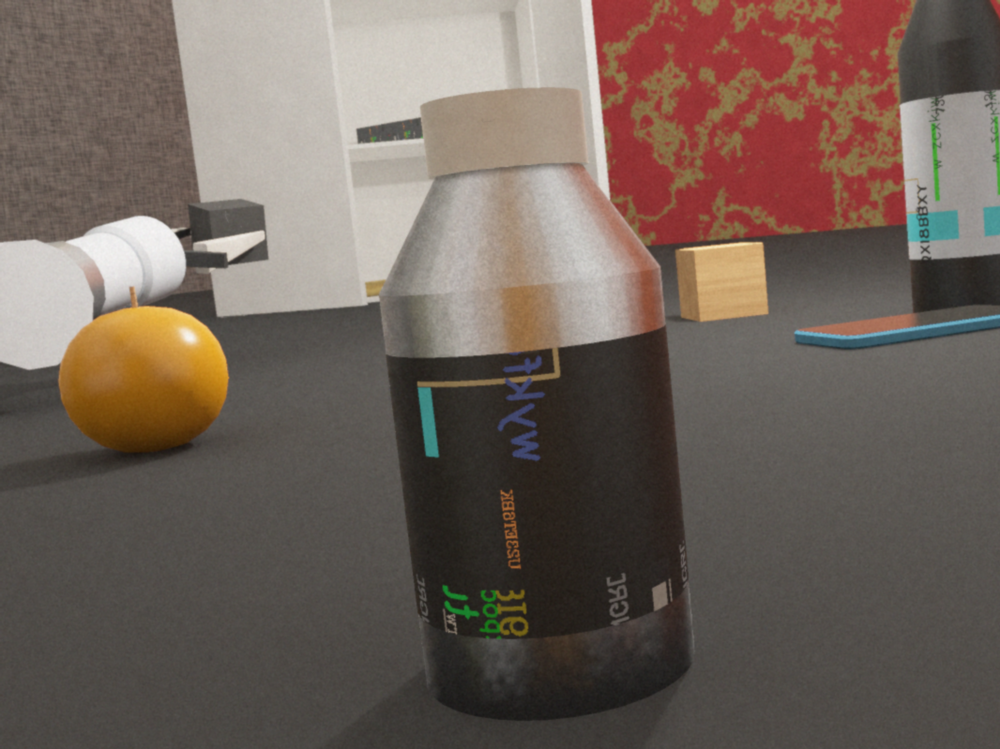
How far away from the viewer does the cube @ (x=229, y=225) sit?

39.1 inches

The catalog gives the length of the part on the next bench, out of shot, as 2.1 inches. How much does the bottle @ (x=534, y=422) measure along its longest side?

4.3 inches

